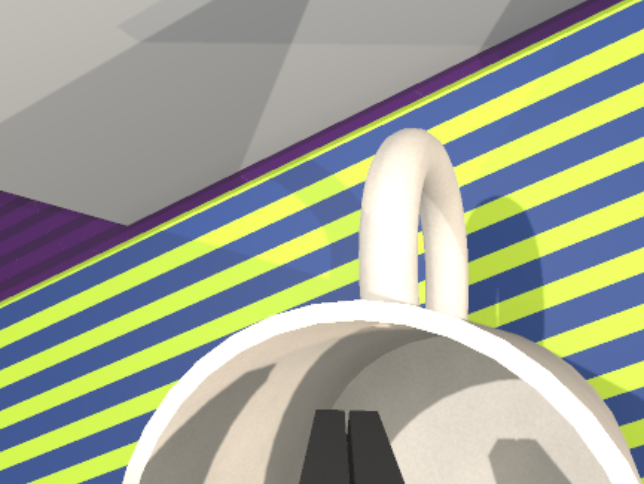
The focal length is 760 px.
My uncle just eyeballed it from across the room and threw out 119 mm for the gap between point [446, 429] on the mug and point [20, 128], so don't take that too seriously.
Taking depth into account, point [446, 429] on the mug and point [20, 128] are 662 mm apart.
